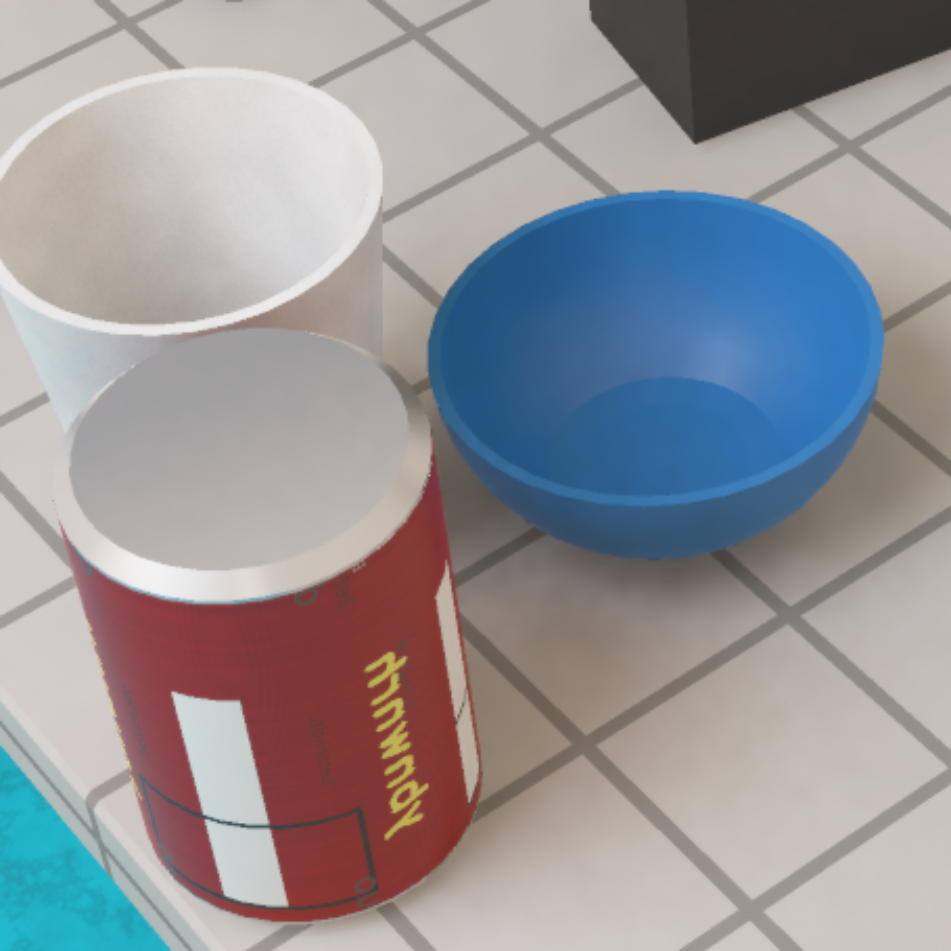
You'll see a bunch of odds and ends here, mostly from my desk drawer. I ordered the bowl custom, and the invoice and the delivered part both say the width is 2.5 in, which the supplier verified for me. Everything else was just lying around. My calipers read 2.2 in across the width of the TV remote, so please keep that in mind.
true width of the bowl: 2.5 in
